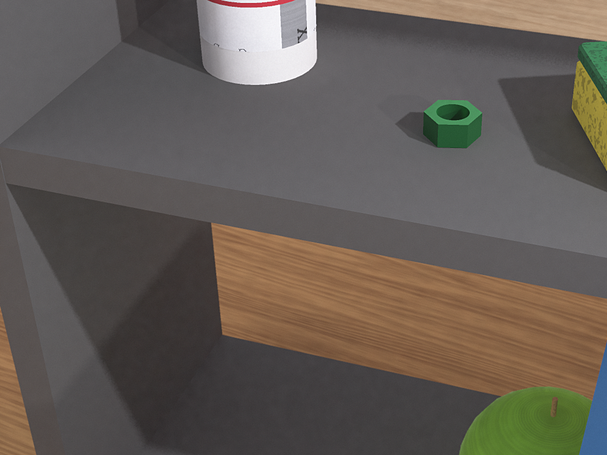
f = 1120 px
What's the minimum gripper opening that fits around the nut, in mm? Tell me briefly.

The nut has a width of 22 millimeters.

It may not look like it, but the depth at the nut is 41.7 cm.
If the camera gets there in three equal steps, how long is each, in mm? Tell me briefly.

That would be 139 millimeters.

